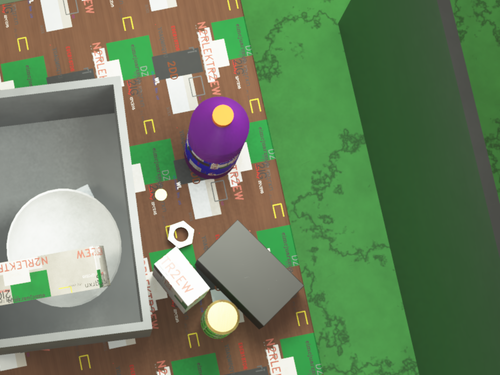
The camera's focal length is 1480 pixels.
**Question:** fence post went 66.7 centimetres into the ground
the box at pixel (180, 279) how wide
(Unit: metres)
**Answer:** 0.08

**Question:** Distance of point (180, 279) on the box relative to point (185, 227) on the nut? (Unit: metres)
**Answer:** 0.18

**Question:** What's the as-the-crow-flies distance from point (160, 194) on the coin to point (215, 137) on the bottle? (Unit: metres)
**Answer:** 0.28

